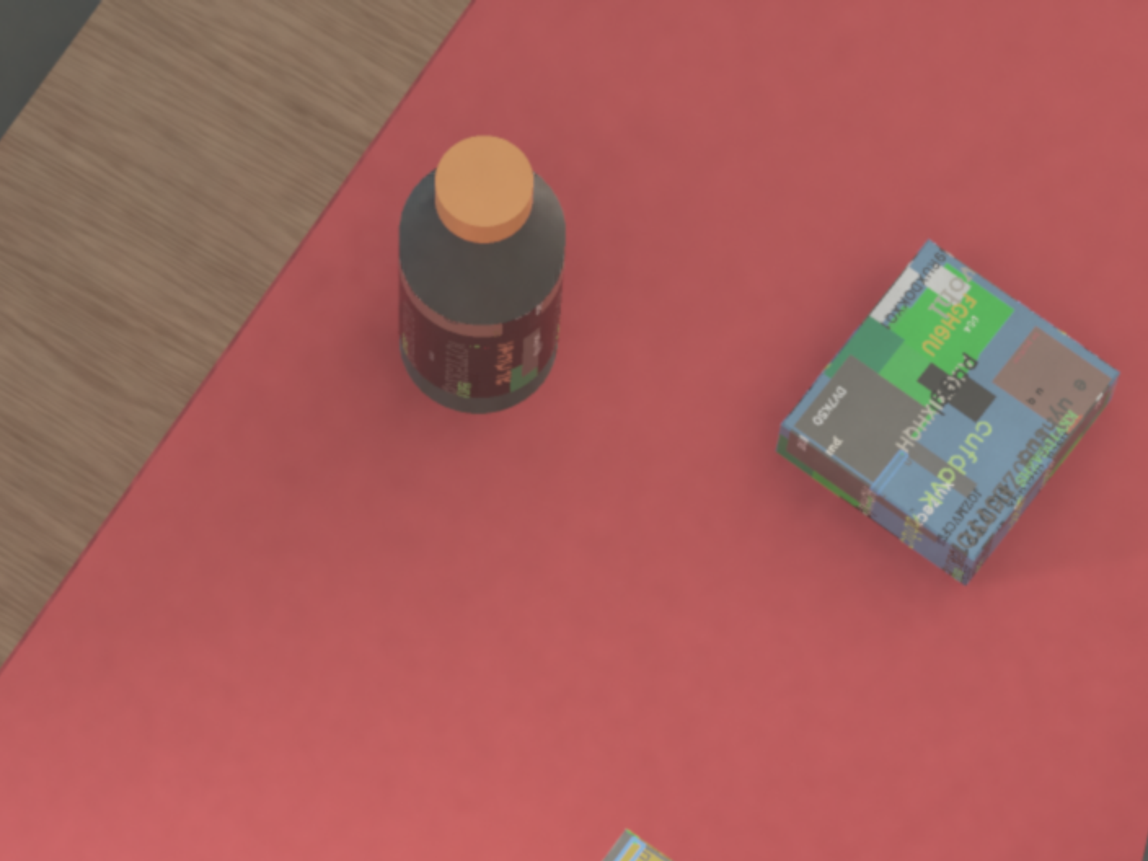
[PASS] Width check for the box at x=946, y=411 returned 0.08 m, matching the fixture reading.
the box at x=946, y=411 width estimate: 0.08 m
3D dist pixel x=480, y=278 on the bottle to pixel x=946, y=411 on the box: 0.17 m
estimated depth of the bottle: 1.68 m
